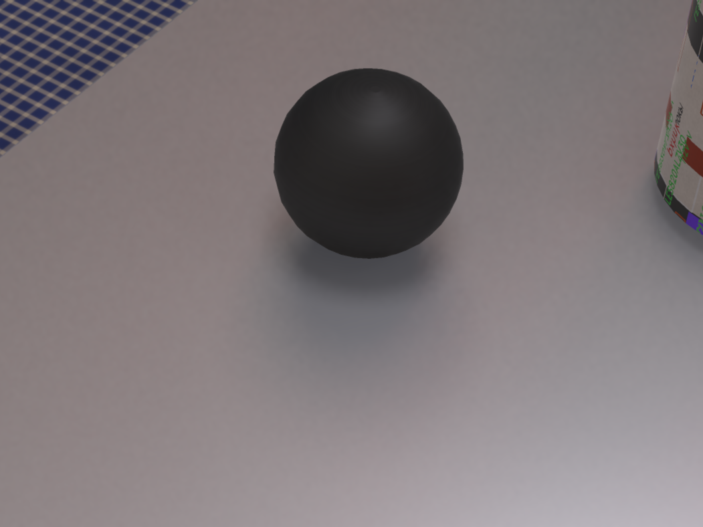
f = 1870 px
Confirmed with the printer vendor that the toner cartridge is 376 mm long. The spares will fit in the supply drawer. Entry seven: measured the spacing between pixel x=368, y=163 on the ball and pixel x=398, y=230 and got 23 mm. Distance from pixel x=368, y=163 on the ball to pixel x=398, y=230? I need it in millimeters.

I get 23 mm.

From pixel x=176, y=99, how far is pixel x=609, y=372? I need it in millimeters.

Straight line: 174 mm.

